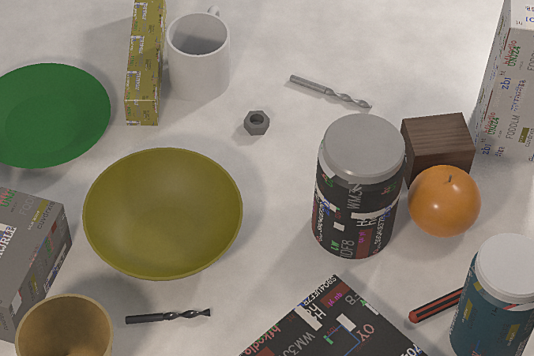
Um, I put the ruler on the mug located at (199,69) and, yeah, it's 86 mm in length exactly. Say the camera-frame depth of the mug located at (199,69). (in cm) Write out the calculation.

True size ≈ 8.6 cm, as given
Edge pixels: (196, 12), (202, 101)
Size in pixels = √((202 − 196)² + (101 − 12)²) = 89 px
Focal length ≈ 1040 px
Depth = focal length × true size / size in pixels = 1040 × 8.6 / 89 = 100.5 cm
